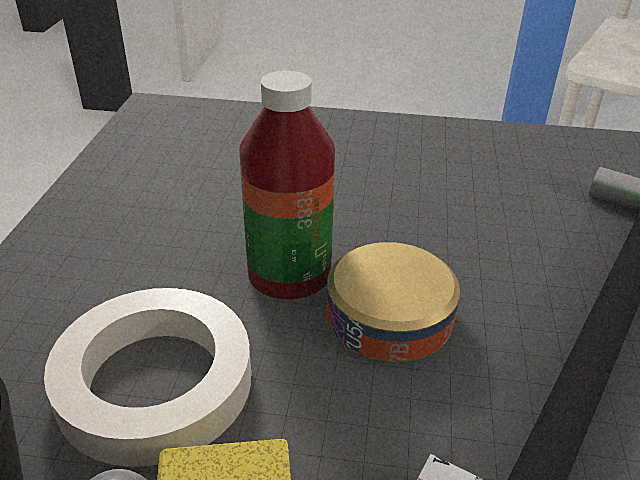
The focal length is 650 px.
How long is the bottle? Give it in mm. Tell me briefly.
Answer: Approximately 154 millimetres.
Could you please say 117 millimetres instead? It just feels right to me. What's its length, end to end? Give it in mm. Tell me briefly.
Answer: Around 154 millimetres, longest side.
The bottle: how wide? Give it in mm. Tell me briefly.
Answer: Somewhere near 58 millimetres.
